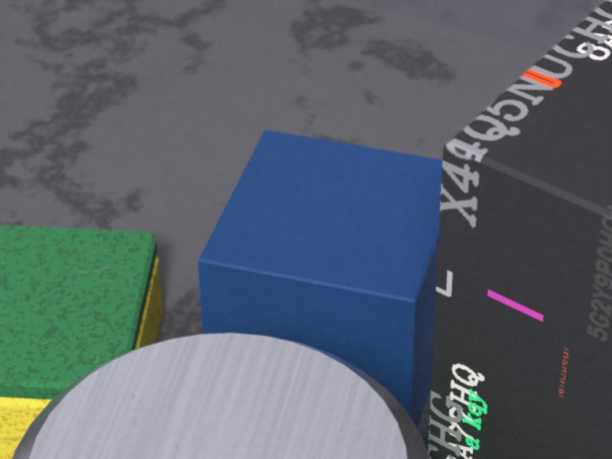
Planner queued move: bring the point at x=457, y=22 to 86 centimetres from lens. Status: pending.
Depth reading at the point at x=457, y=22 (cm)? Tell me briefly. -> 220.2 centimetres or so.
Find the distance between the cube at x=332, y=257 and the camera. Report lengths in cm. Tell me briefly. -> Somewhere near 40.5 centimetres.
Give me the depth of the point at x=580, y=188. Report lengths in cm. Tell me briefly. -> Estimated at 26 centimetres.
